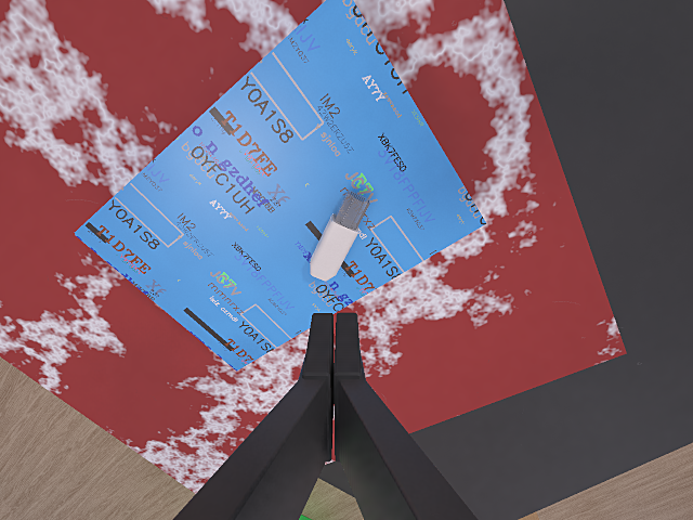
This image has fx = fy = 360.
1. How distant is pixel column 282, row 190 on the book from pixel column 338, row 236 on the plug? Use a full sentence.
The straight-line distance between pixel column 338, row 236 on the plug and pixel column 282, row 190 on the book is 3.6 centimetres.
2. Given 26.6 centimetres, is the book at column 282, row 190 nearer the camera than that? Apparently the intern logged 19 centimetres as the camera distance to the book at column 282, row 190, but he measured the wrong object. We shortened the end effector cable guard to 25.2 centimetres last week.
yes
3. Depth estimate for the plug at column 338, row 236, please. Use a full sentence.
The z-distance from the camera to the plug at column 338, row 236 is 17.7 centimetres.
